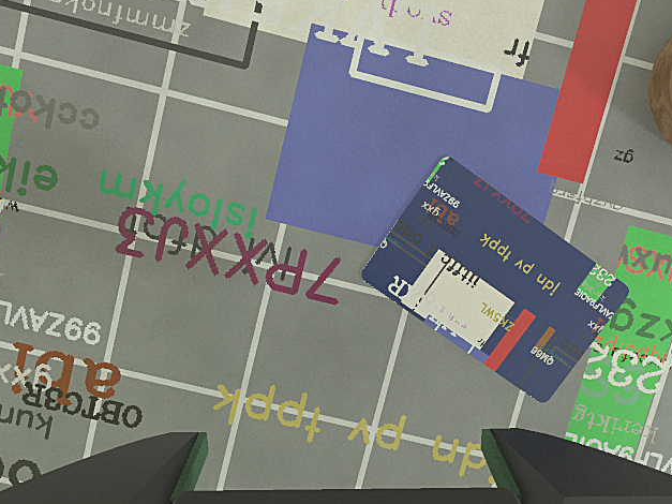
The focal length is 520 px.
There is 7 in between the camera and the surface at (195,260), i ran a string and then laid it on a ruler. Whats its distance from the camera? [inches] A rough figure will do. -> 7 in, going by the figure you gave.
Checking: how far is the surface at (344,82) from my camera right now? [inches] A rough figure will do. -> 7 in from the camera.
